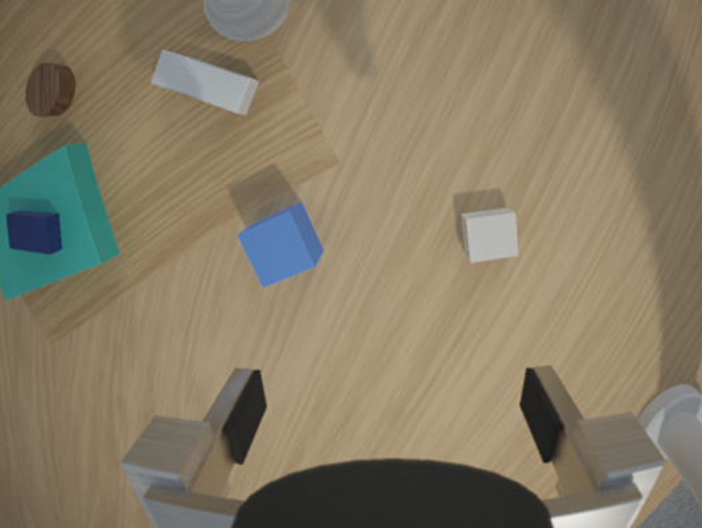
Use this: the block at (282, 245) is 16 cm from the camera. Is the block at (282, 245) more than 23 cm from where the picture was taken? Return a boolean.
false
